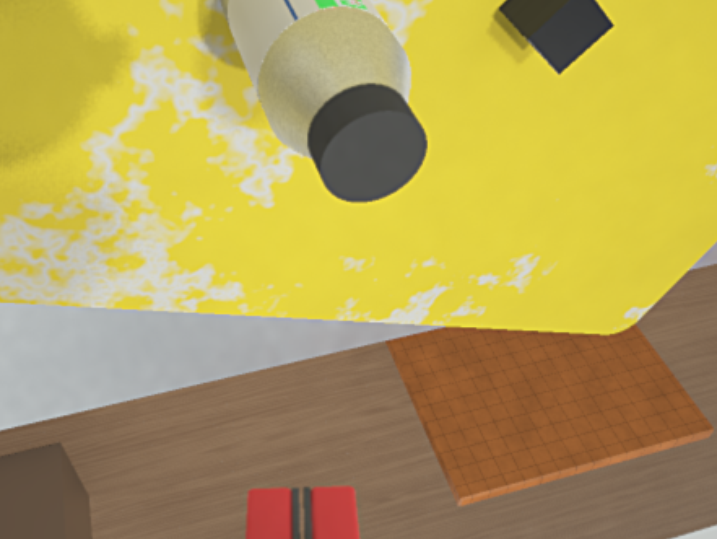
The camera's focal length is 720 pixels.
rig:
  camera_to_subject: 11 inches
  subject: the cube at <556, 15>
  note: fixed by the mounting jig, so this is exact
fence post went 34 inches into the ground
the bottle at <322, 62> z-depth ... 8 inches
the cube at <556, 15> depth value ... 11 inches
